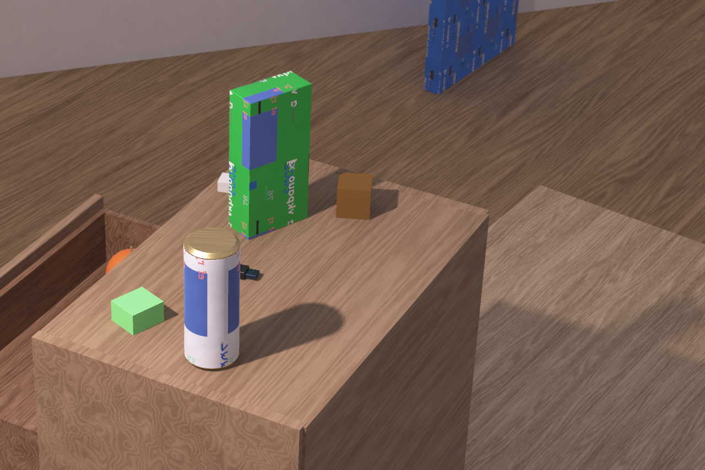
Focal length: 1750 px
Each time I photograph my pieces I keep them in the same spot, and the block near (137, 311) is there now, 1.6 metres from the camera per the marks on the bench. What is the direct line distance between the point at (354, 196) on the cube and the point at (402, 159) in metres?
2.55 metres
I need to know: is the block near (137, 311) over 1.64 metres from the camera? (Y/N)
N
